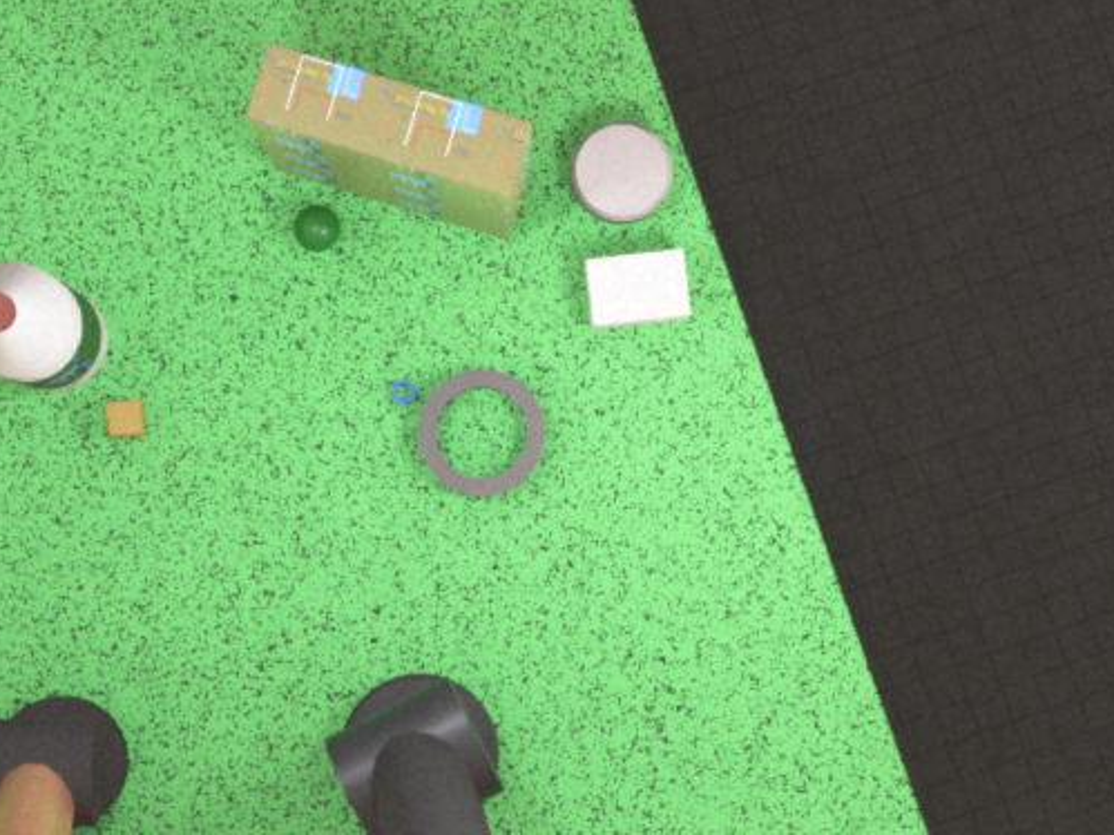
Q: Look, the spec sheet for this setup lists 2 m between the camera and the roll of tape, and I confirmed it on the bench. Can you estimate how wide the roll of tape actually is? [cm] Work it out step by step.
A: Depth ≈ 200.0 cm, as given
Endpoints: (418, 433), (543, 433)
Size in pixels = 543 - 418 = 125 px
Focal length ≈ 3010 px
True size = depth · size in pixels / focal length = 200.0 · 125 / 3010 = 8.3 cm
